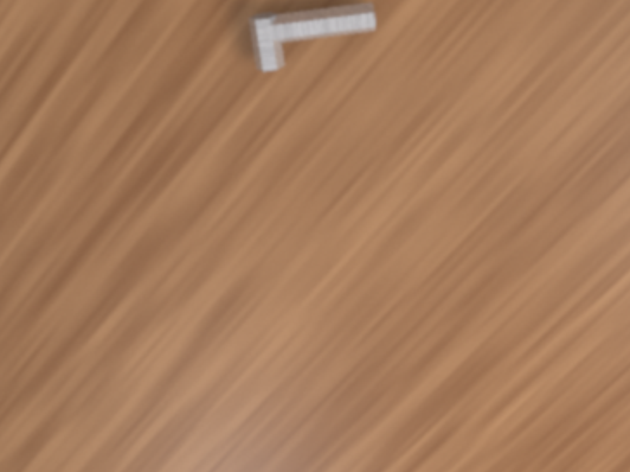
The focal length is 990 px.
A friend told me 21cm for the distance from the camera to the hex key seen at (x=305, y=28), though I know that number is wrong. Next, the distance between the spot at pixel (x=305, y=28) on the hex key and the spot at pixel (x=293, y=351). 12cm.
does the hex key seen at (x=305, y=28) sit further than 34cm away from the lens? Nope.
